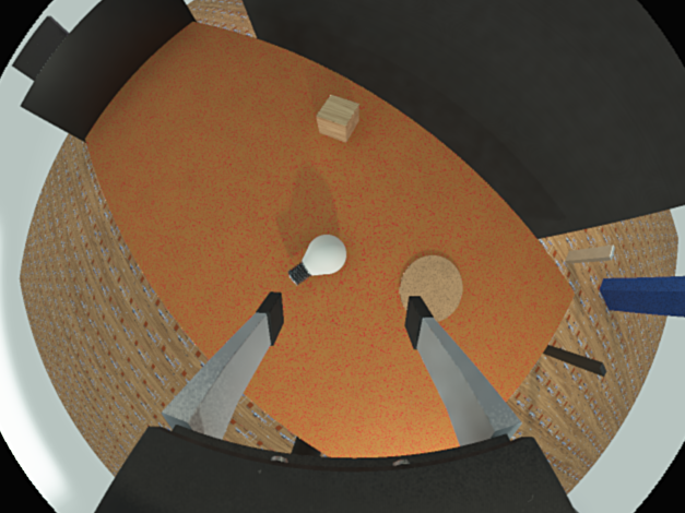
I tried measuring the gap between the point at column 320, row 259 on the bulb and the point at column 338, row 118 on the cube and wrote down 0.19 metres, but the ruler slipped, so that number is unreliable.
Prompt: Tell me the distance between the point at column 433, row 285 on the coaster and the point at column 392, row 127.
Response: Around 0.273 metres.

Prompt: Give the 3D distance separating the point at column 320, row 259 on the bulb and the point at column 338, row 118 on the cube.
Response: Around 0.212 metres.

